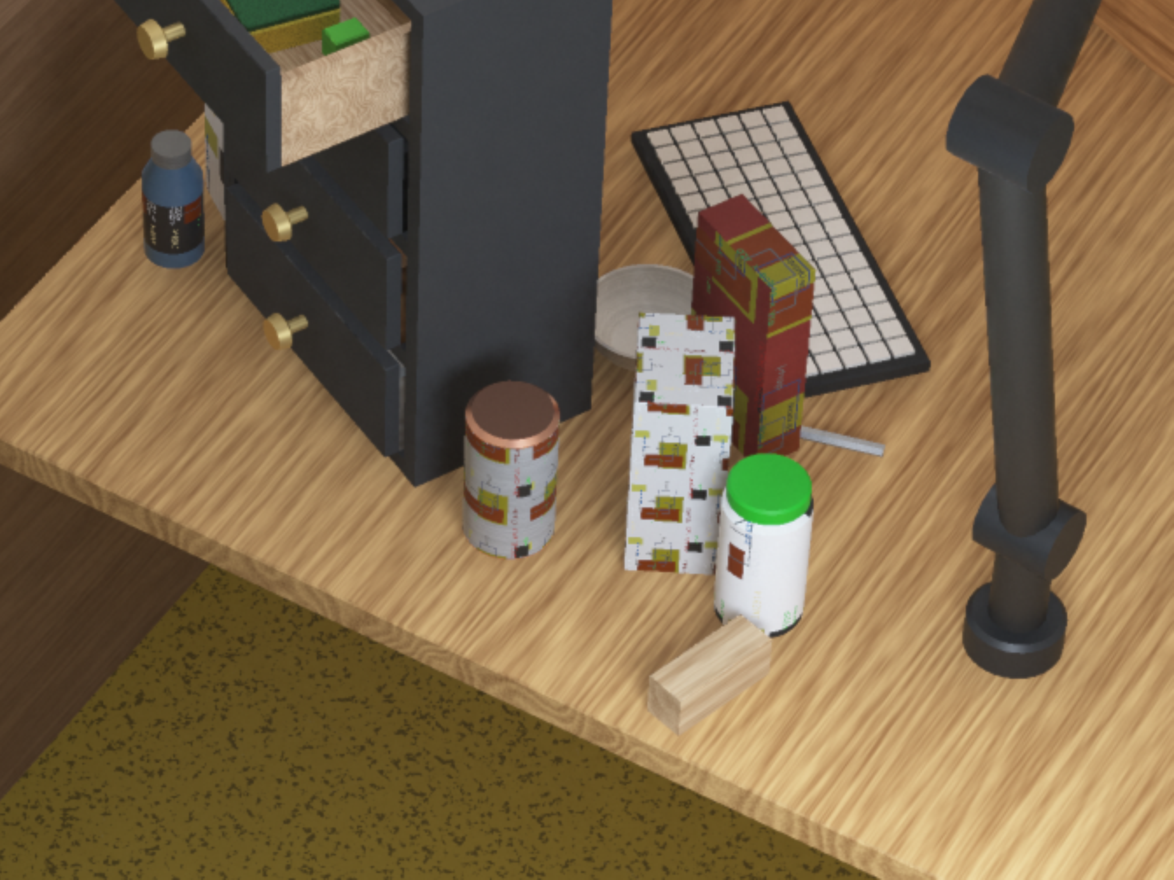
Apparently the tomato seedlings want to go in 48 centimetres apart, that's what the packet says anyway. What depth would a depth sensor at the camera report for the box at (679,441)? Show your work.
True size: about 6.6 cm
Opposite edges: (632, 440), (728, 446)
Size in the image = sqrt((728 - 632)^2 + (446 - 440)^2) = 96 px
Focal length: about 4980 px
Distance from the camera = focal length * true size / size in the image = 4980 * 6.6 / 96 = 342.4 cm
